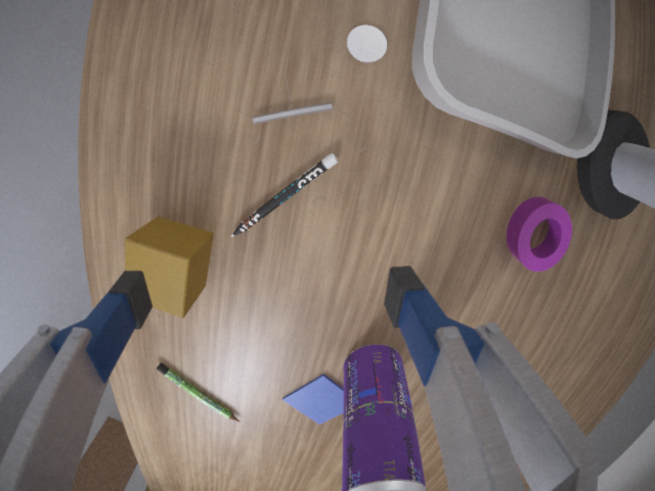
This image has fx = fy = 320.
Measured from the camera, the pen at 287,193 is 21 centimeters away.
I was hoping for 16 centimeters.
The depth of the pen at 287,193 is 21 centimeters.
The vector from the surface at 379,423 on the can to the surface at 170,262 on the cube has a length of 17 centimeters.
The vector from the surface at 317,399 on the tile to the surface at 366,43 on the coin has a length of 30.3 centimeters.
